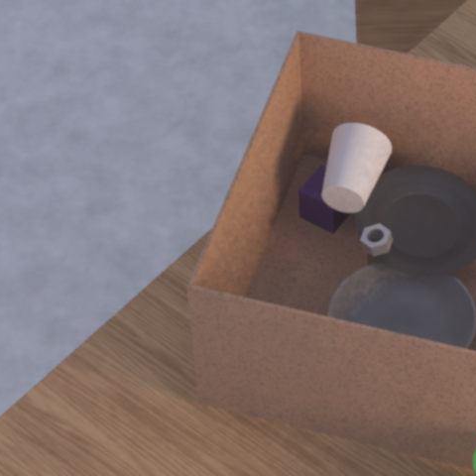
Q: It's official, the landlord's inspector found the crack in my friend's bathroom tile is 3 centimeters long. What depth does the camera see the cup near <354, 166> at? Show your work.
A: True size ≈ 6.3 cm
Edge pixels: (329, 155), (376, 179)
Apparent size = √((376 − 329)² + (179 − 155)²) = 53 px
Focal length ≈ 2160 px
Distance = focal length × true size / apparent size = 2160 × 6.3 / 53 = 256.8 cm
